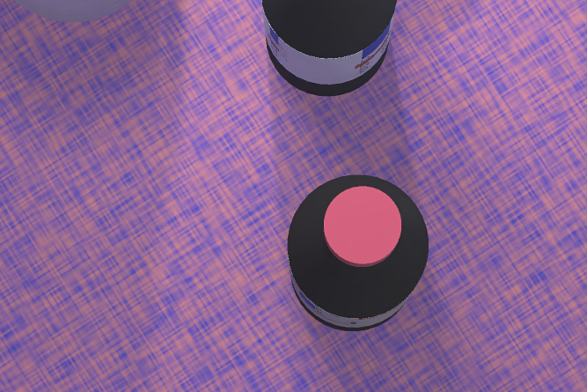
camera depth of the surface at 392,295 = 40.1 inches
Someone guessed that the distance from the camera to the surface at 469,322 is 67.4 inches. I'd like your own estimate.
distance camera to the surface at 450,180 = 46.1 inches
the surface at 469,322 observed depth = 45.9 inches
